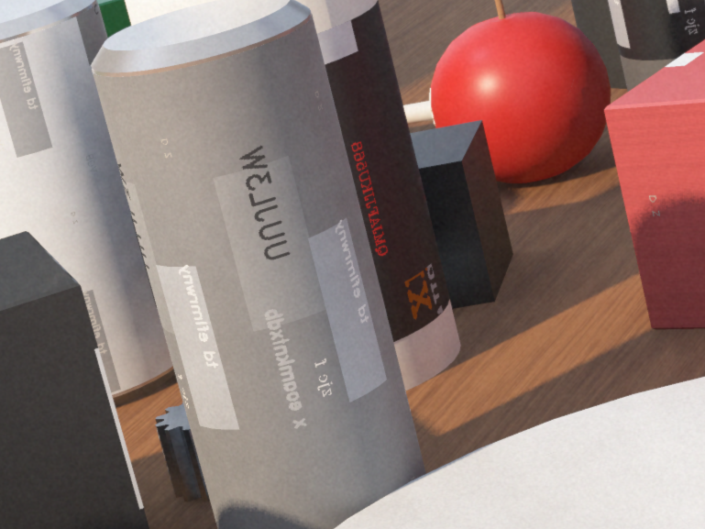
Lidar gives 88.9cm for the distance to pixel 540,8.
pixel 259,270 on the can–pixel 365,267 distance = 2.3cm.
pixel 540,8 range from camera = 88.9cm.
